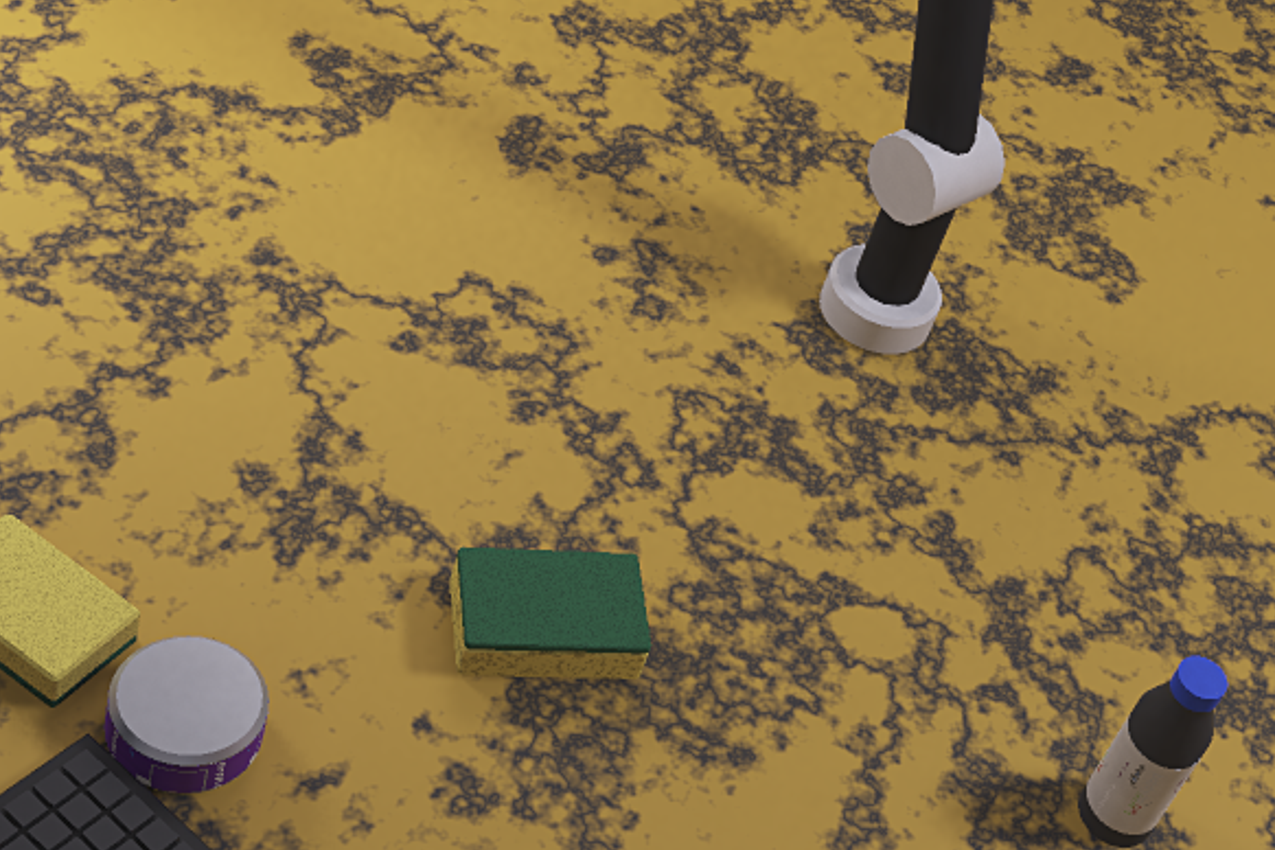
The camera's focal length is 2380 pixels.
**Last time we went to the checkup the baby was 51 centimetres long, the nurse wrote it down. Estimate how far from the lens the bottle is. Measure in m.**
~1.38 metres.

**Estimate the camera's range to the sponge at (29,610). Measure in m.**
~1.31 metres.

